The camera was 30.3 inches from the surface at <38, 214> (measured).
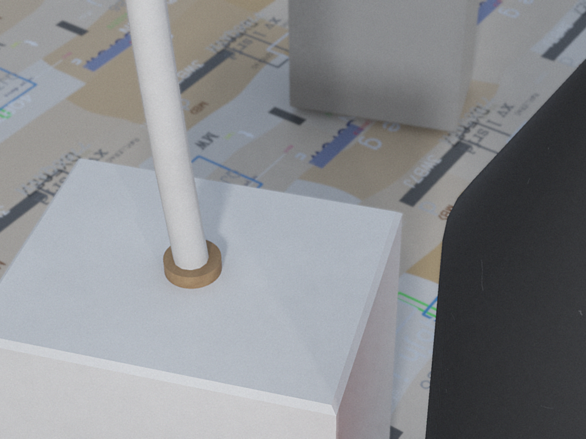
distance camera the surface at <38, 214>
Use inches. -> 30.3 inches.
